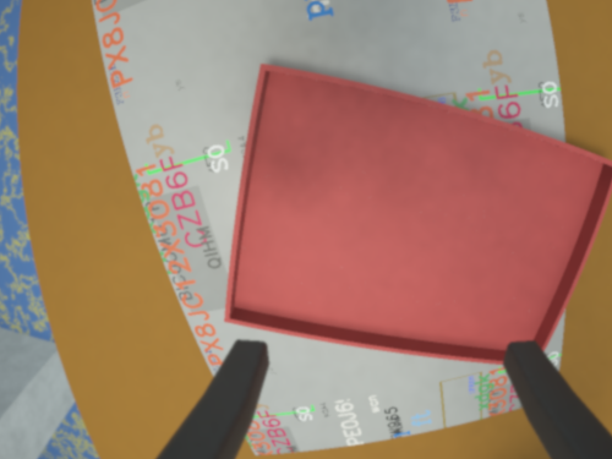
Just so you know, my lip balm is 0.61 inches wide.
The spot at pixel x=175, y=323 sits 9.2 inches from the camera.
